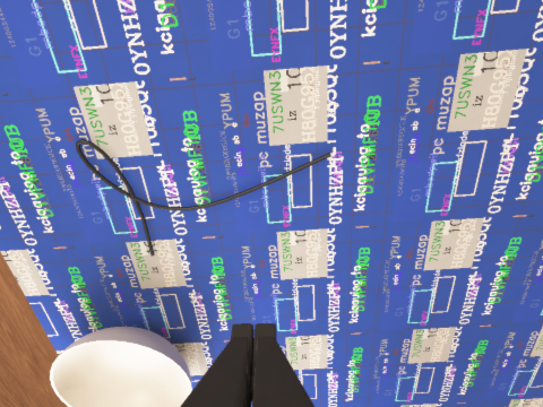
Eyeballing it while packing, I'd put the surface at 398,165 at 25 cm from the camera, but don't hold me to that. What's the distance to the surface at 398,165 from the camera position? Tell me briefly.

Around 33.2 cm.

